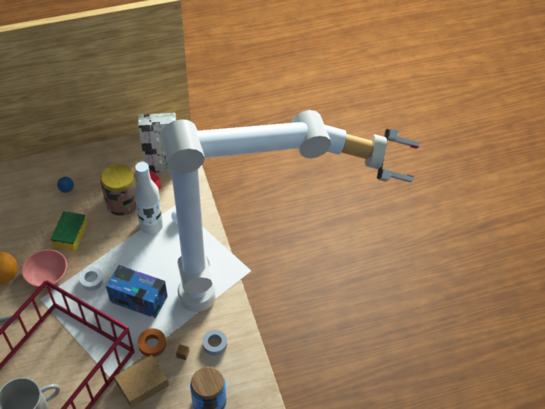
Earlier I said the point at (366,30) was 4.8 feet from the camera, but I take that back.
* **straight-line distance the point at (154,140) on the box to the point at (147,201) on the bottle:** 0.7 feet.
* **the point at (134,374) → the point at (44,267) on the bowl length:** 1.3 feet.
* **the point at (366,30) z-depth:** 12.1 feet.
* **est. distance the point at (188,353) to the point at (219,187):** 4.5 feet.
